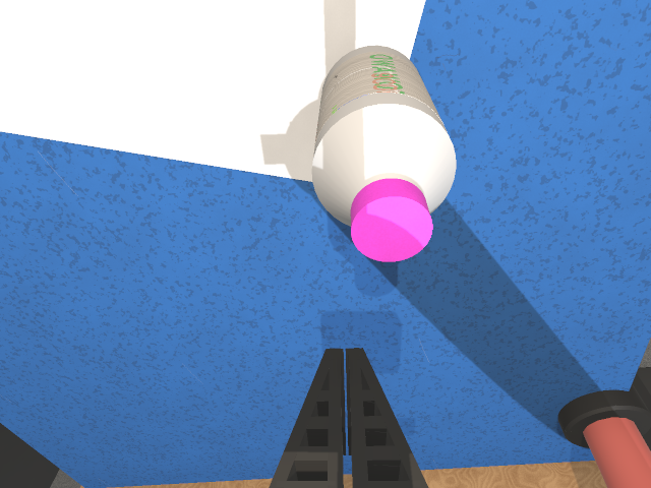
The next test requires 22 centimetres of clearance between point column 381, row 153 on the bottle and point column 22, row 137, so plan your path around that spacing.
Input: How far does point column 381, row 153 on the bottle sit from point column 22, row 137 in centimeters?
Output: 27.1
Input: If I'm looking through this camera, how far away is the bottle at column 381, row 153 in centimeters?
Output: 16.2
